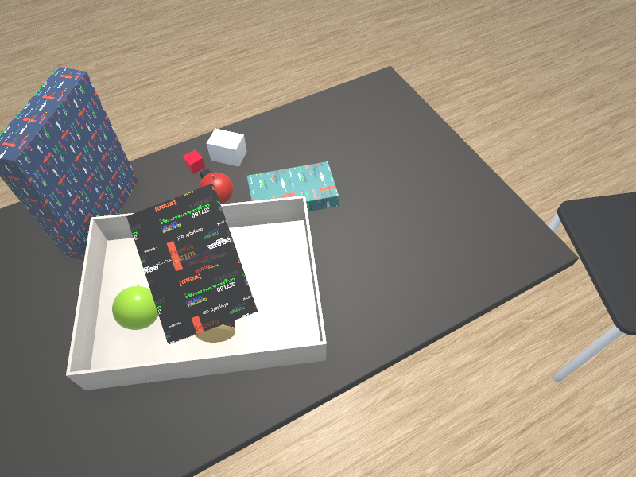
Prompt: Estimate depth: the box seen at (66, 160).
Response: 824 millimetres

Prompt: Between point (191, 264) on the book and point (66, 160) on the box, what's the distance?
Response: 278 millimetres

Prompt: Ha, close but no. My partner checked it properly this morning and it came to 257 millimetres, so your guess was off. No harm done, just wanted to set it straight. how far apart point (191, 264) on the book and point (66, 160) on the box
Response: 257 millimetres

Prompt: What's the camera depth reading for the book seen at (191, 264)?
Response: 739 millimetres

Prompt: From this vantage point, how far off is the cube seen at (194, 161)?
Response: 972 millimetres

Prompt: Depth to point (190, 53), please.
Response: 2454 millimetres

